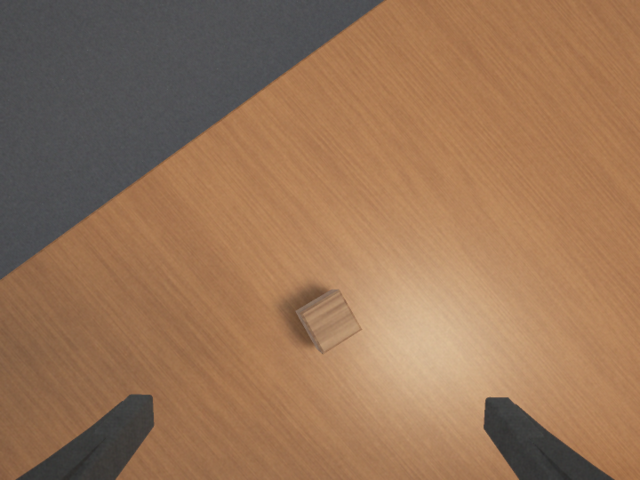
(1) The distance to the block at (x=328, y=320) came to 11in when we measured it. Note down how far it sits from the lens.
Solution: 11in
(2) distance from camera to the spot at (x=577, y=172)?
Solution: 14.7in
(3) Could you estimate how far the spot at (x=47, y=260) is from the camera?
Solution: 11.2in
